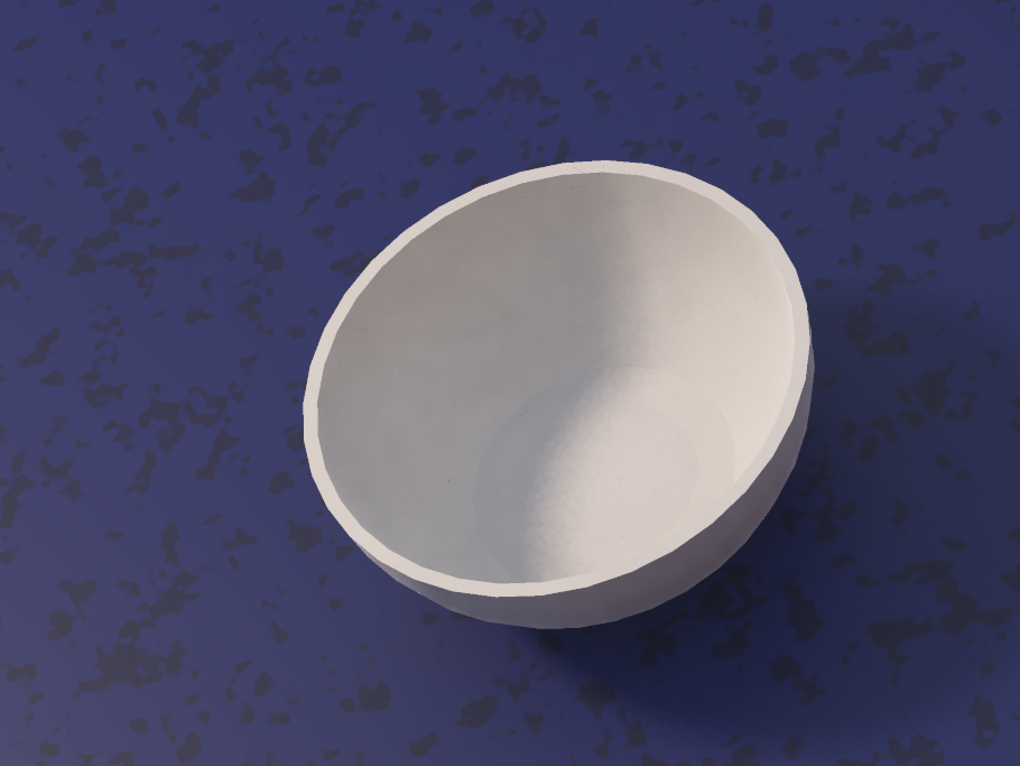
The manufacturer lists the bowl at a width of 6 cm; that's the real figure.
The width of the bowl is 6 cm.
